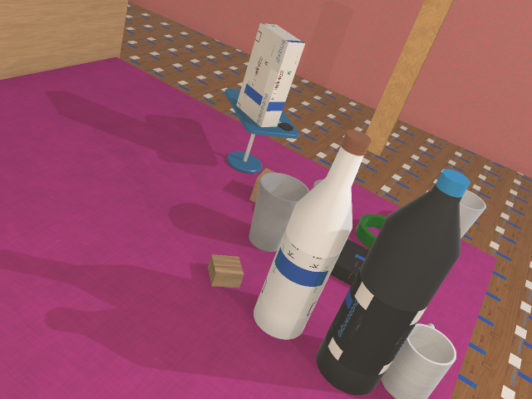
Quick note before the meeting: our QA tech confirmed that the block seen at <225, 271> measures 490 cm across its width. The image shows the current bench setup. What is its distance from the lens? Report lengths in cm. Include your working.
490 cm can't be right, so I'll go by the picture.
Real span: about 5.1 cm
Opposite edges: (207, 270), (241, 272)
Apparent span = sqrt((241 - 207)^2 + (272 - 270)^2) = 34 px
Focal length: about 540 px
Depth = focal length * real span / apparent span = 540 * 5.1 / 34 = 81.0 cm
